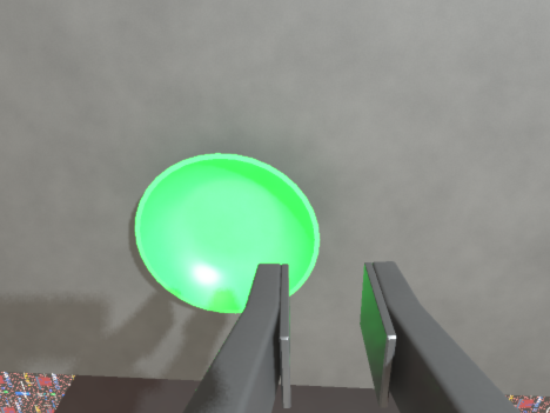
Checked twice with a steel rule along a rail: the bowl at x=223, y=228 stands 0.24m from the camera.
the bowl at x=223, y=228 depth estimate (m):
0.24
